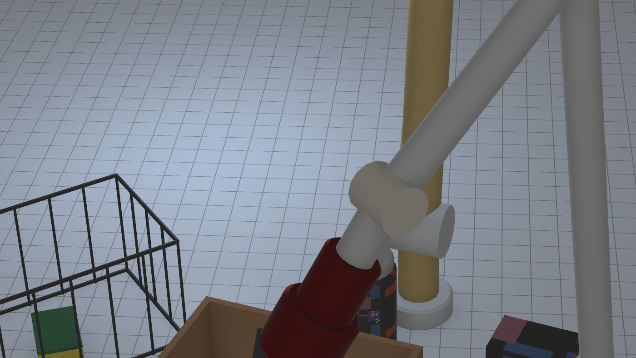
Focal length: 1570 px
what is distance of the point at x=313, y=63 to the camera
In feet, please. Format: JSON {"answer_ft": 9.4}
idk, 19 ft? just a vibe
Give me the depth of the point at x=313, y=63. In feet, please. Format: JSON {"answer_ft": 9.4}
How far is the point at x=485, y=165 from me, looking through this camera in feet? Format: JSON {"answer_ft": 8.3}
